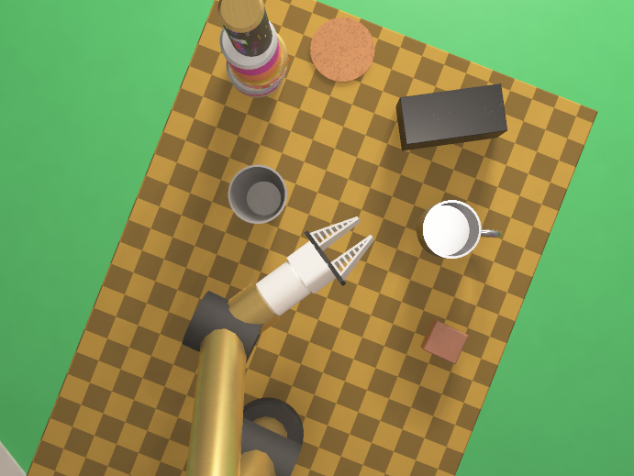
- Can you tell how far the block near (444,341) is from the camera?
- Around 48.9 inches
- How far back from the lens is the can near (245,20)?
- Around 38.6 inches
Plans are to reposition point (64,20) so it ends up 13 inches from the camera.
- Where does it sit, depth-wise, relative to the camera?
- Around 78.1 inches
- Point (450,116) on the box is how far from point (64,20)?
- Around 44.6 inches
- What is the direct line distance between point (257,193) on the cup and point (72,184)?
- Around 32.8 inches
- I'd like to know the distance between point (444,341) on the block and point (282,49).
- Around 18.7 inches
